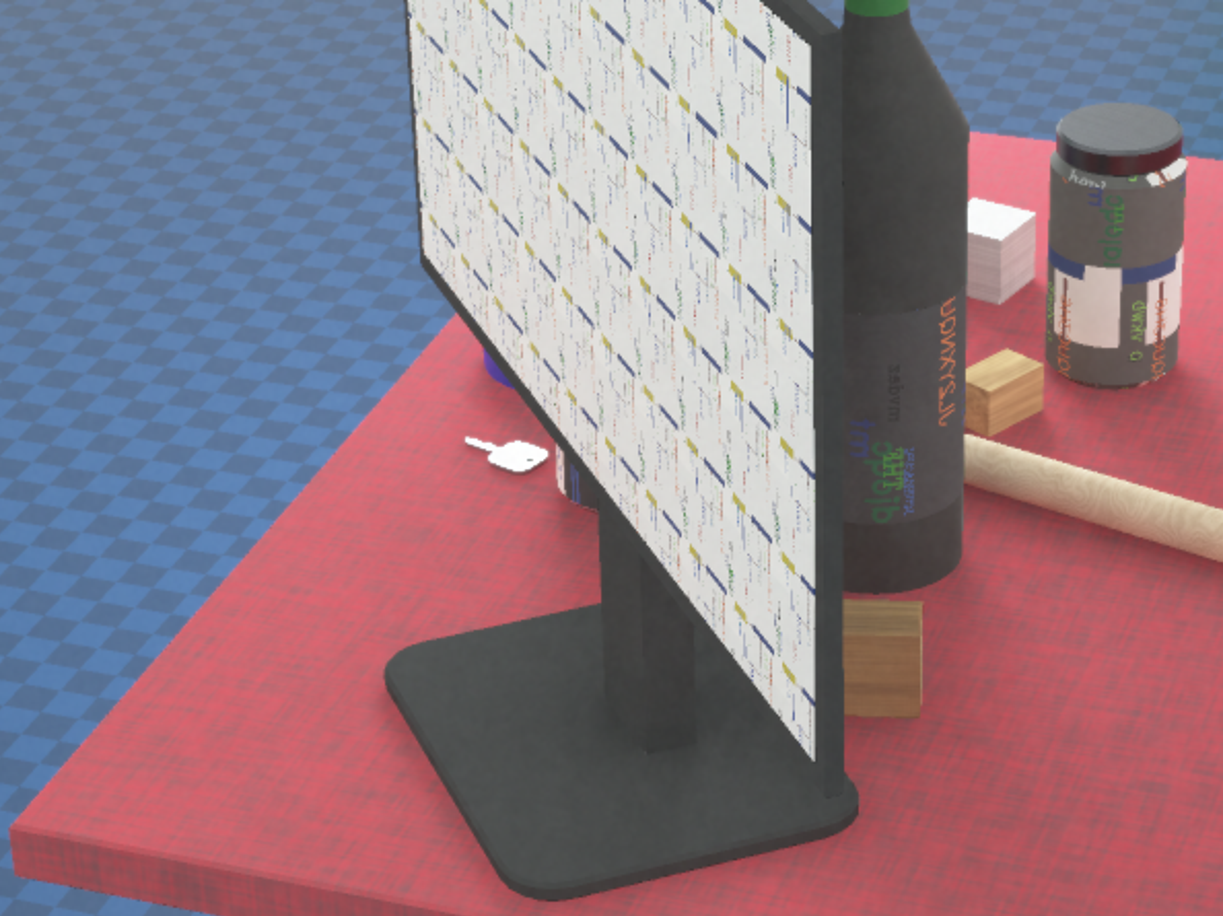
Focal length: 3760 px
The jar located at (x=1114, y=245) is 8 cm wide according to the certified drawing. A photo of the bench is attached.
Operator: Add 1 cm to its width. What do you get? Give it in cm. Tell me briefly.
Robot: Going by the figure you gave, it's 9 cm.
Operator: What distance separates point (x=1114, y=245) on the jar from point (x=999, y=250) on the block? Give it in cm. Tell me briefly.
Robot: Straight line: 15 cm.
